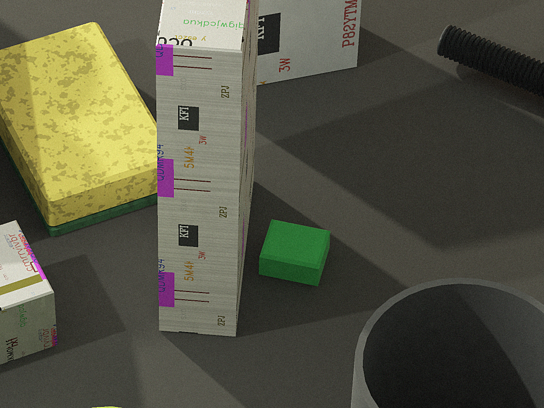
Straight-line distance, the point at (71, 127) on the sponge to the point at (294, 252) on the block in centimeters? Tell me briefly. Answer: Around 11.7 centimetres, point to point.
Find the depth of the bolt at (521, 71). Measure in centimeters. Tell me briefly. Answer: About 118.4 centimetres.
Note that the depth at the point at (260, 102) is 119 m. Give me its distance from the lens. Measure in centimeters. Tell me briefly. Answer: About 119 centimetres, going by the photo. Is 119 m a typo?
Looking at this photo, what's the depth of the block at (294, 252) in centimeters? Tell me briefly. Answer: The block at (294, 252) sits about 111.2 centimetres away.
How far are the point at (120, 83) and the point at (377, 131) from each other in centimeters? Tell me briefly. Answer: About 12 centimetres apart.
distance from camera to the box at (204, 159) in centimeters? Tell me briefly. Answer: 101.5 centimetres, roughly.
